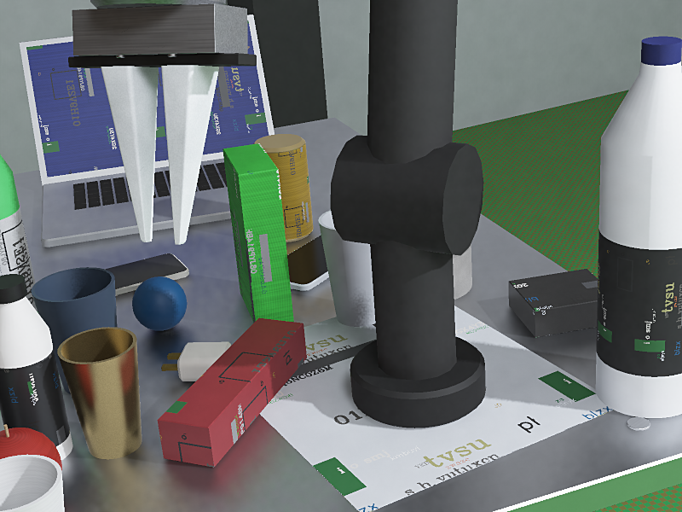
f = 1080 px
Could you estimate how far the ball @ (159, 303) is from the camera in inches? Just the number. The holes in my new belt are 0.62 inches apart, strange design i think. 43.4
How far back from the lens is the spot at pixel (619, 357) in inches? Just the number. 35.6
